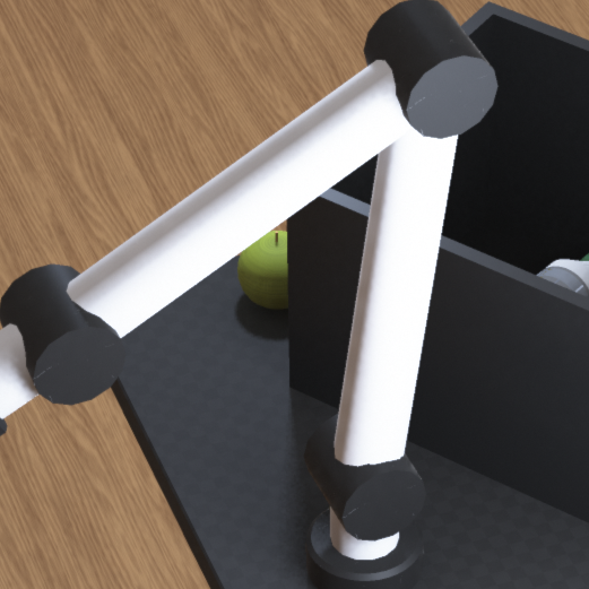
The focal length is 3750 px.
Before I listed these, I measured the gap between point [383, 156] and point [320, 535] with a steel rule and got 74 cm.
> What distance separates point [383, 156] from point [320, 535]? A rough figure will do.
74 cm
